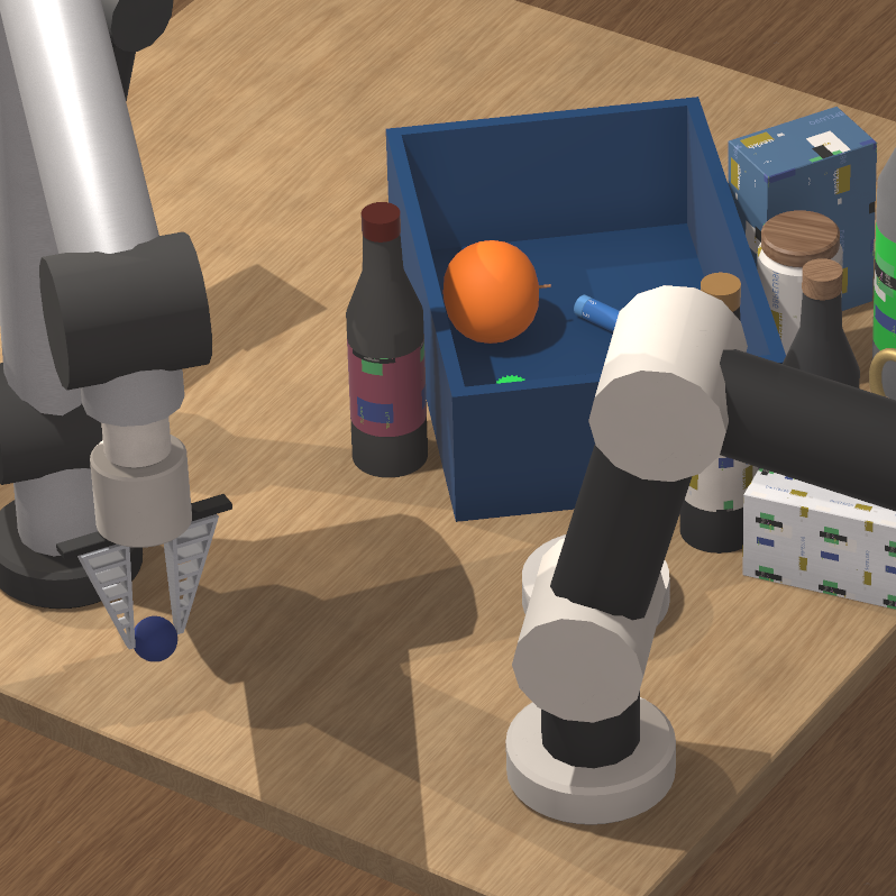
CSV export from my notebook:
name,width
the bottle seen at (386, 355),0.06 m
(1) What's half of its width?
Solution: 0.03 m
